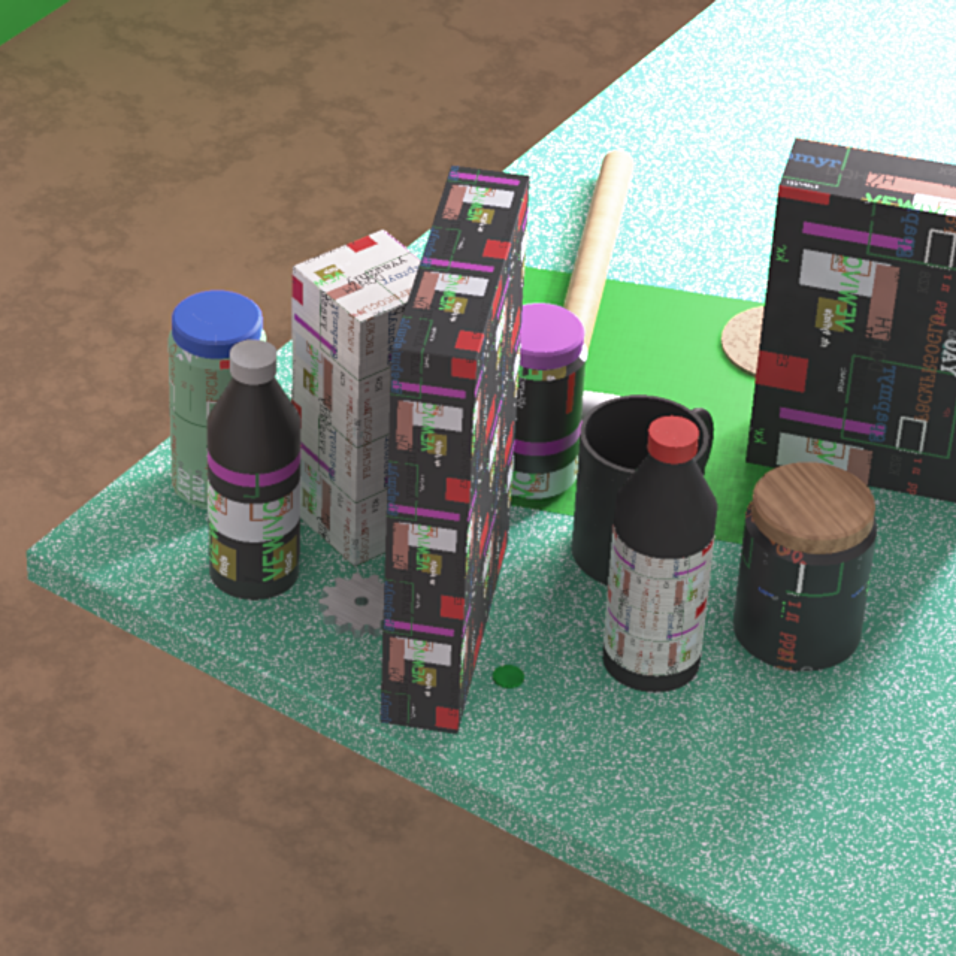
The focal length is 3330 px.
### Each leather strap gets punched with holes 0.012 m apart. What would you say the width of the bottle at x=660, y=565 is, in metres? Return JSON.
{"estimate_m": 0.06}

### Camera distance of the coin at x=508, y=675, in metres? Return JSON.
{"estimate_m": 2.14}

